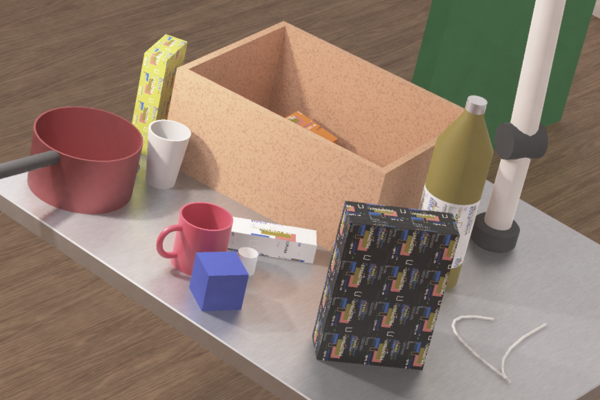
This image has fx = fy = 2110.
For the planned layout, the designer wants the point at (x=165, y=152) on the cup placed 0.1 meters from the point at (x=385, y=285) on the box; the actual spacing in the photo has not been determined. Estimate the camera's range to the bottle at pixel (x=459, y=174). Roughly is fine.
About 3.1 meters
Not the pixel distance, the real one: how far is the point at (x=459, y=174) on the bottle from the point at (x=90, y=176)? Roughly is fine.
About 0.6 meters
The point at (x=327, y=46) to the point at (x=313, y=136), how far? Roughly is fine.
About 0.3 meters
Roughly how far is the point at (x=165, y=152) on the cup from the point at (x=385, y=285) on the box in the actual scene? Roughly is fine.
About 0.5 meters
